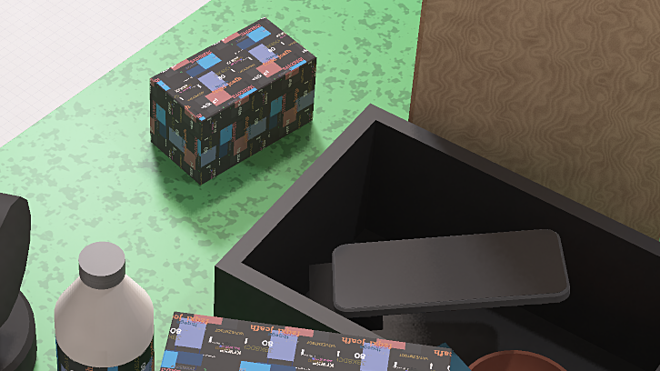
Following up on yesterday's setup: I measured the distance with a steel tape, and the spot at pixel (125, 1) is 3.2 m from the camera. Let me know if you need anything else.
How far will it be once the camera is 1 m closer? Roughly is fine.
2.2 m
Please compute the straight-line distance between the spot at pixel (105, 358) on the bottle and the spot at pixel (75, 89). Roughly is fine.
1.6 m
